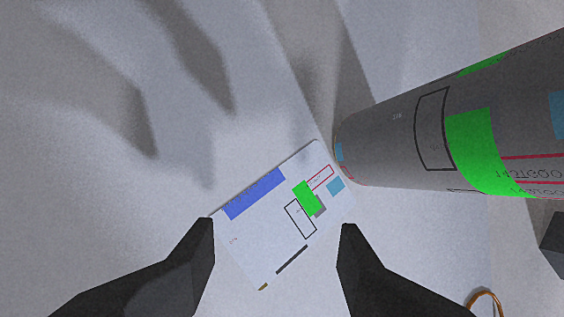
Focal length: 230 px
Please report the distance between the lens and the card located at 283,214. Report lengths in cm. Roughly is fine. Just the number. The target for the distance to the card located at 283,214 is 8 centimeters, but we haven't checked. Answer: 14
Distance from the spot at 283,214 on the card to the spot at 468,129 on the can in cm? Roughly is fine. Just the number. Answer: 10
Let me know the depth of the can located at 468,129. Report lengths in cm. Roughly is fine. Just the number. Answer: 7
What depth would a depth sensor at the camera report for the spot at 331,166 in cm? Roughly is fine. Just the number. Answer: 15
